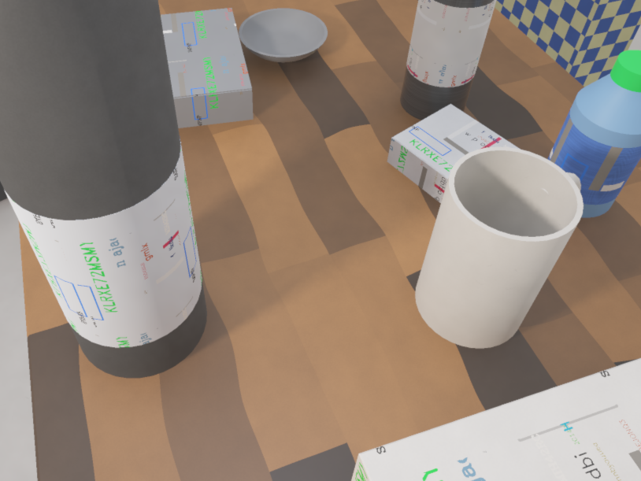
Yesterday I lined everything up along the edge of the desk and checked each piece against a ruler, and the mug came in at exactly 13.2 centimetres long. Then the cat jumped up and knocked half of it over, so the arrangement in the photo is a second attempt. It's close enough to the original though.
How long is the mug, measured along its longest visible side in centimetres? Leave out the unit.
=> 13.2
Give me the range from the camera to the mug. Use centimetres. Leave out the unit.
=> 33.6
